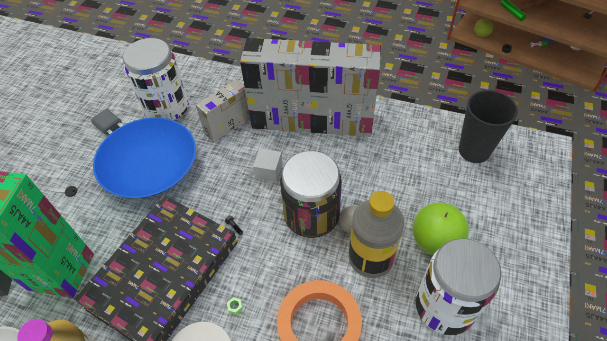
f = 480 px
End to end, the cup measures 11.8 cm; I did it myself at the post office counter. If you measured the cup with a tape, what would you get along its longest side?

11.8 cm

